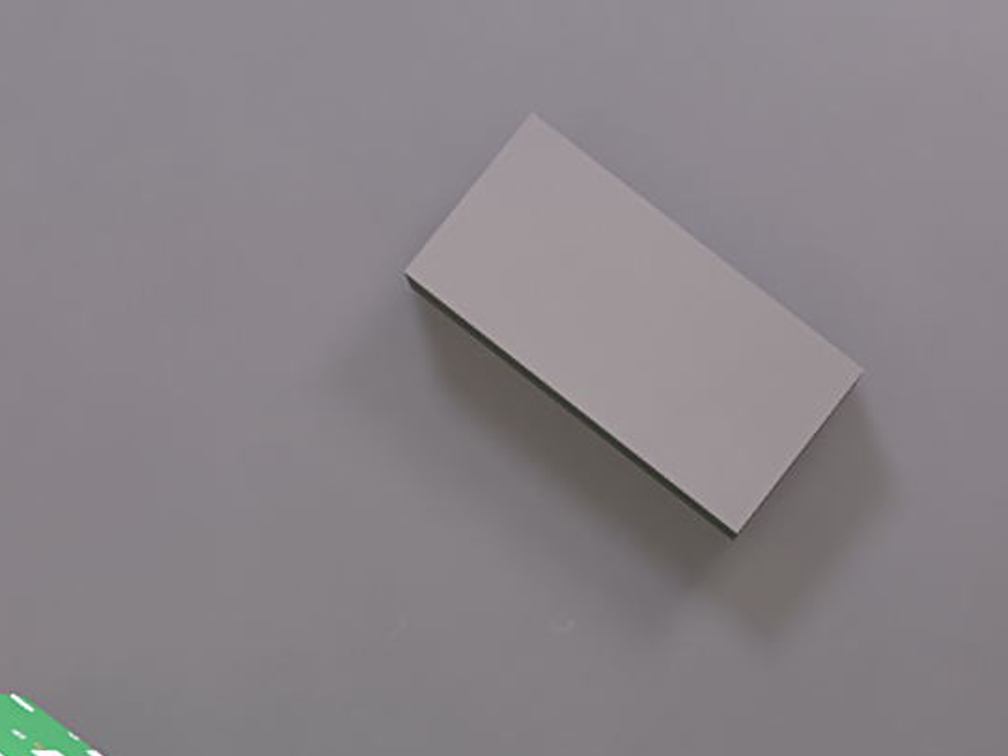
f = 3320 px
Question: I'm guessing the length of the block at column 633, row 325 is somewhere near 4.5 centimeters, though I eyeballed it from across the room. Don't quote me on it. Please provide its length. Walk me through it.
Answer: Depth ≈ 56.5 cm
Edges: (466, 194), (798, 455)
Span in pixels = √((798 - 466)² + (455 - 194)²) = 422 px
True span = depth · span in pixels / focal length = 56.5 · 422 / 3320 = 7.2 cm
